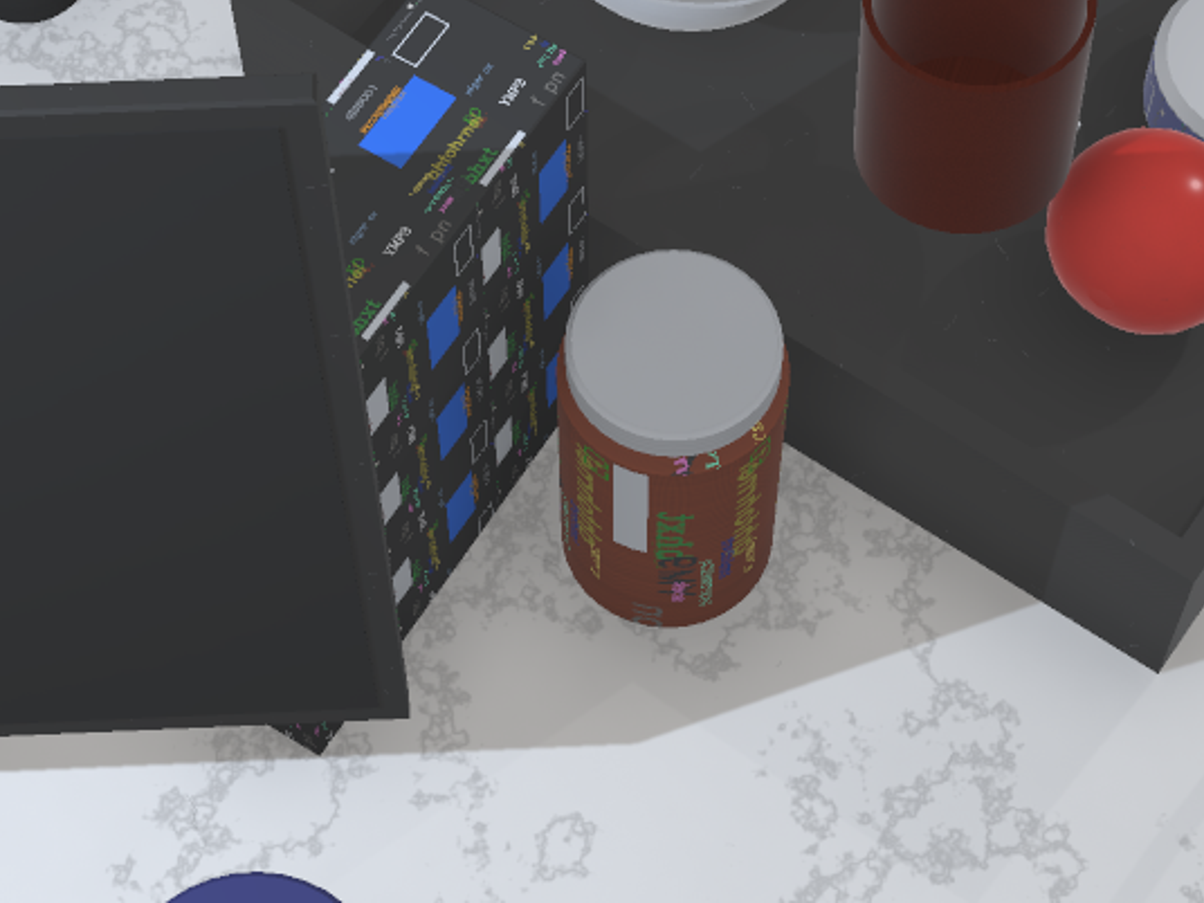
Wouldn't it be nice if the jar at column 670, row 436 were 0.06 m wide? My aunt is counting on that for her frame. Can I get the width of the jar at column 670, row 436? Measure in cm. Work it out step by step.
Distance from the camera ≈ 97.8 cm
Edges: (560, 439), (782, 439)
Apparent size = 782 − 560 = 222 px
Focal length ≈ 3070 px
Actual size = distance from the camera × apparent size ÷ focal length = 97.8 × 222 ÷ 3070 = 7.1 cm
